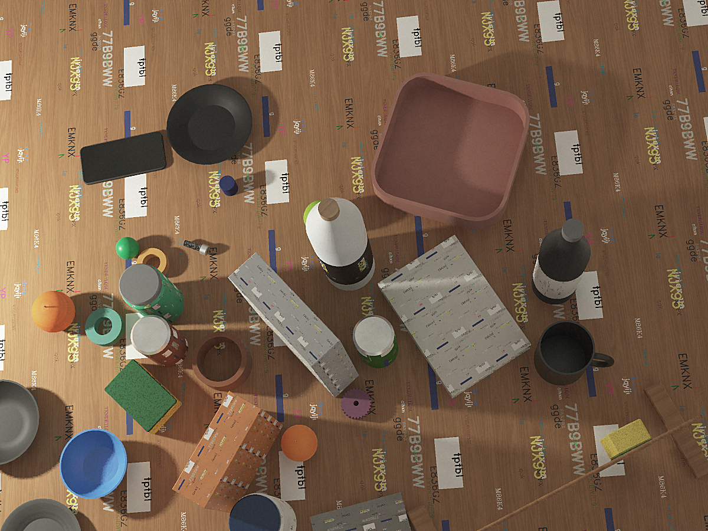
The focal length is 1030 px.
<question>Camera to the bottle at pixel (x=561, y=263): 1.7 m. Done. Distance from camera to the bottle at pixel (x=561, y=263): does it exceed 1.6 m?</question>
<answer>yes</answer>
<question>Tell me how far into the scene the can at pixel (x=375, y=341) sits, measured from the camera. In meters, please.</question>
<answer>~1.8 m</answer>
